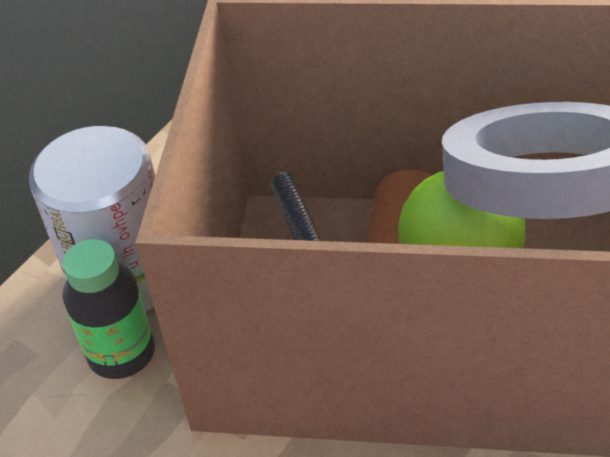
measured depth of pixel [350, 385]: 57cm
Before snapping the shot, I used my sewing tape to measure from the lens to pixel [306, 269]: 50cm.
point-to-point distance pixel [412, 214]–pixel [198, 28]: 84cm
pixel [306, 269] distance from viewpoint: 50cm
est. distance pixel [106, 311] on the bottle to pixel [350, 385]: 15cm
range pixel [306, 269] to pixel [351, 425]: 14cm
